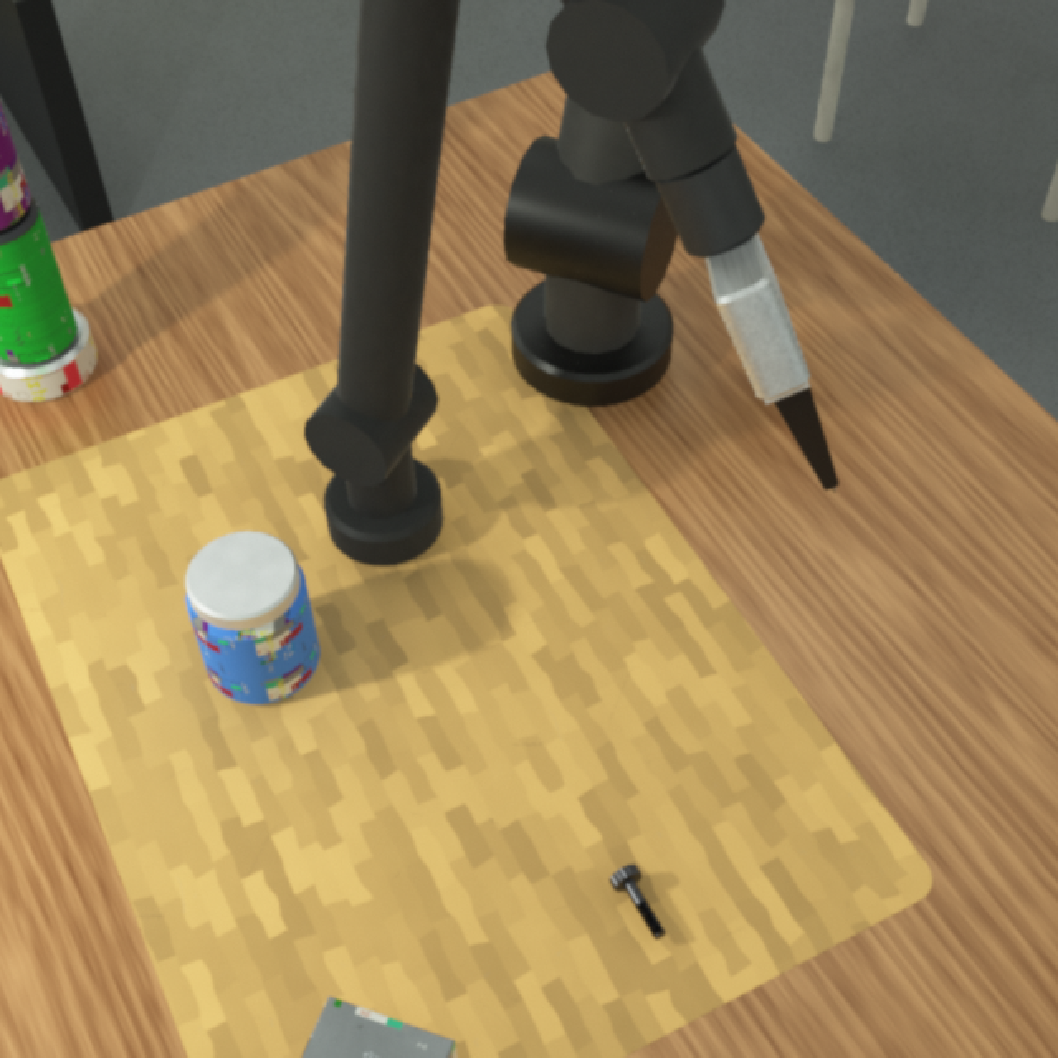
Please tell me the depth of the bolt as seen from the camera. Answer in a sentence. The depth is 0.899 m.
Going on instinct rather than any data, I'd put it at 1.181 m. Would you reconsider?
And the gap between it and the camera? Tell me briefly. Somewhere near 0.899 m.
